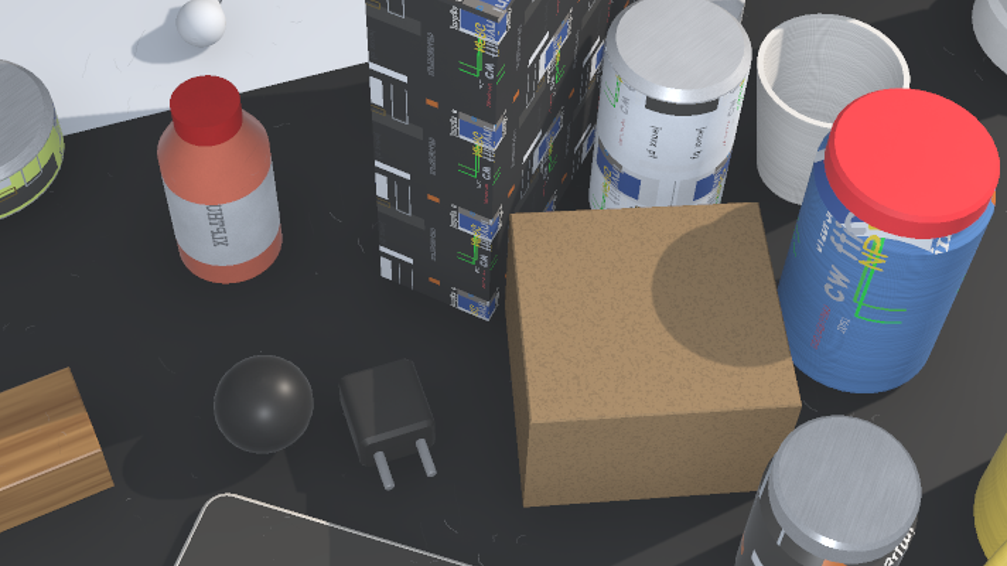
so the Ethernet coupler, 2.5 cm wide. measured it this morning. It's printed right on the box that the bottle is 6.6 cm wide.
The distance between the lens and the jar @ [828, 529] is 84.1 cm.
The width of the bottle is 6.6 cm.
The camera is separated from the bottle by 98.4 cm.
